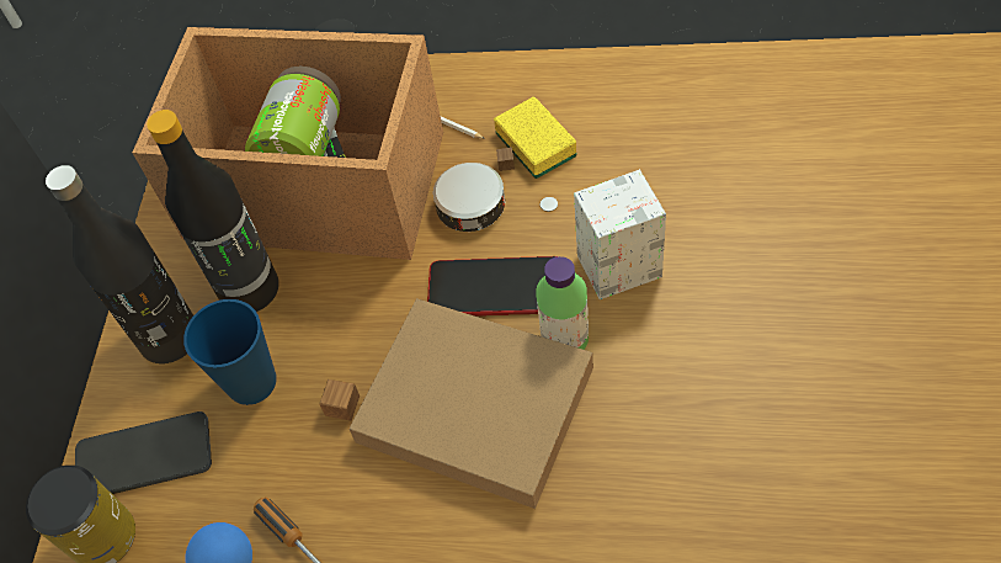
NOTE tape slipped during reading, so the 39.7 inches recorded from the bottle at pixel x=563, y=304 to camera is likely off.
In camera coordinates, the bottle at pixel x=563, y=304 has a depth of 43.2 inches.
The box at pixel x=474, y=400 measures 8.3 inches across.
